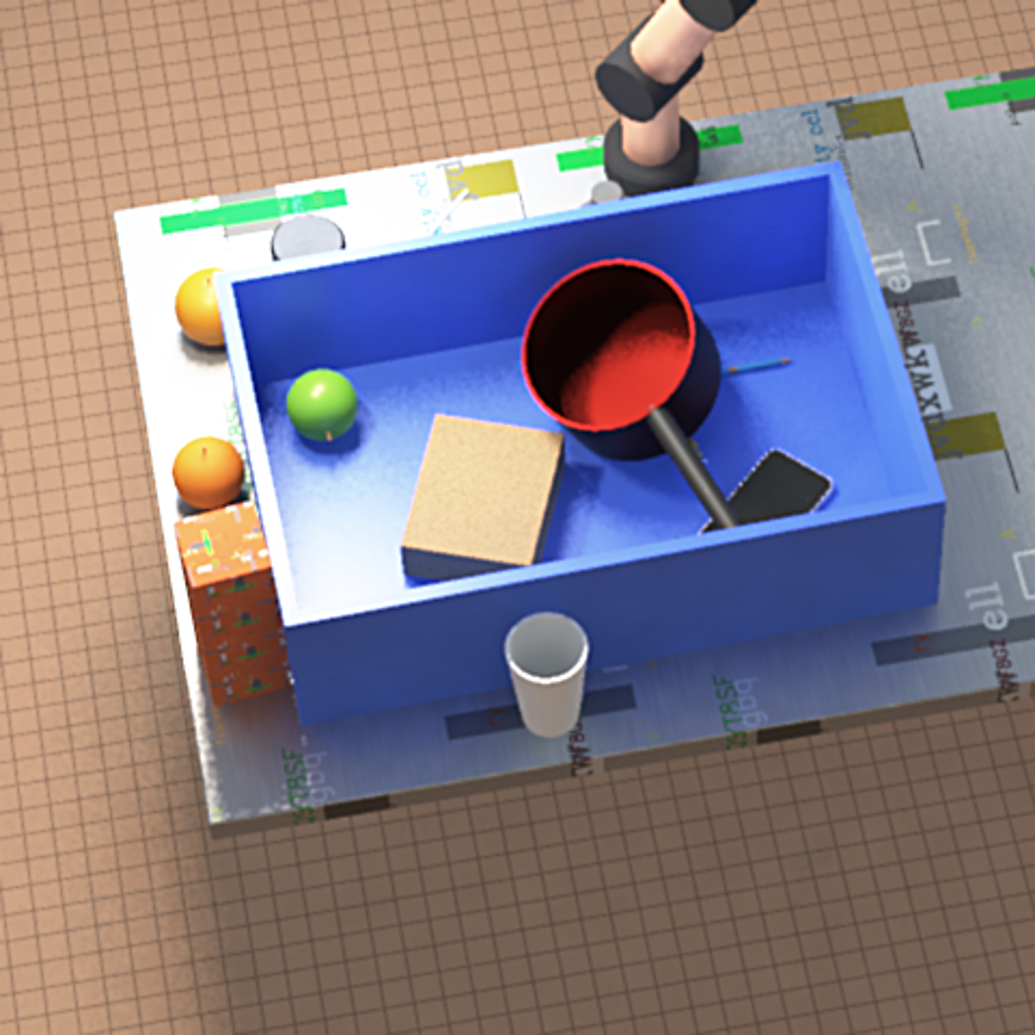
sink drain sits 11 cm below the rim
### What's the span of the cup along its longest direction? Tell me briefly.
Estimated 12 cm.

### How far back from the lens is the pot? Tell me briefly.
Its depth is about 407 cm.

